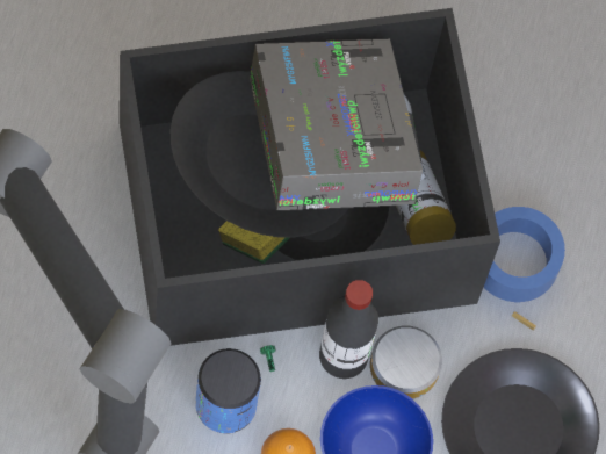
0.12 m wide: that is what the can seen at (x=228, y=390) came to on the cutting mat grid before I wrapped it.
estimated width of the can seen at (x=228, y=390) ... 0.12 m
